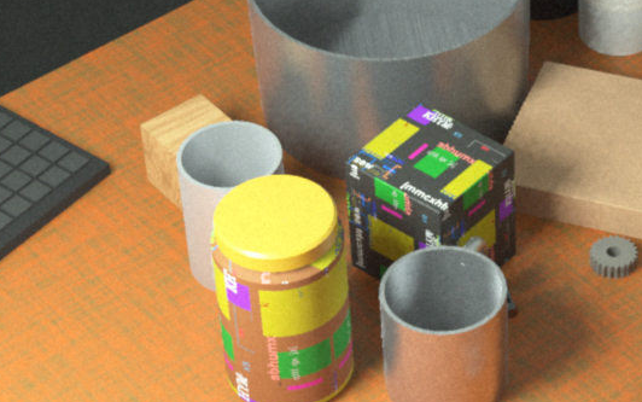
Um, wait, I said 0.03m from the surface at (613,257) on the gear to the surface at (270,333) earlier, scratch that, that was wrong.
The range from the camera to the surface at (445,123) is 1.75m.
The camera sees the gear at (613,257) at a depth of 1.76m.
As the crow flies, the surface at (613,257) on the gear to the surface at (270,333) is 0.26m.
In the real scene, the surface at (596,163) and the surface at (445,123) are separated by 0.13m, point to point.
